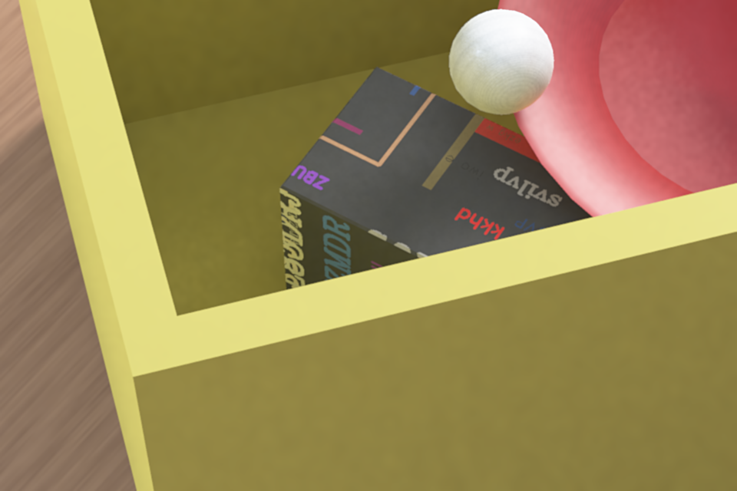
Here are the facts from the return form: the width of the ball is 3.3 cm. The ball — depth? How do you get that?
True size ≈ 3.3 cm (given)
Opposite edges: (449, 62), (553, 62)
Apparent size = 553 - 449 = 104 px
Focal length ≈ 2120 px
Distance from the camera = focal length * true size / apparent size = 2120 * 3.3 / 104 = 67.3 cm
